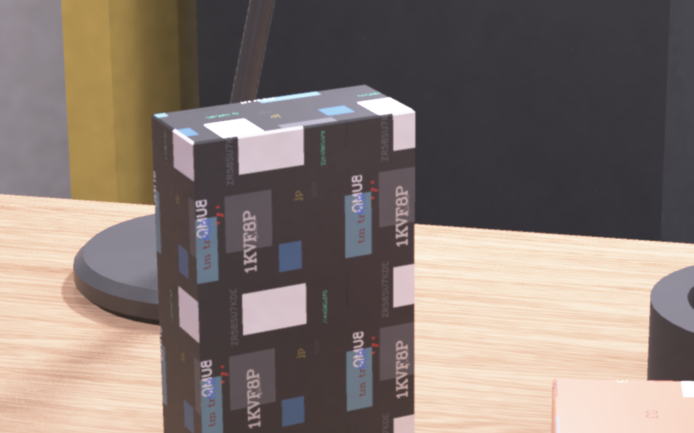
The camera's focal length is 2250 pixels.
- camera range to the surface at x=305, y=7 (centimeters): 254
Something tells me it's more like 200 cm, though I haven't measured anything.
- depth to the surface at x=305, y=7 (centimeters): 254
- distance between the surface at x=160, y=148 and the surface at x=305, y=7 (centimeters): 172
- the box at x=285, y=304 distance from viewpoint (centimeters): 84
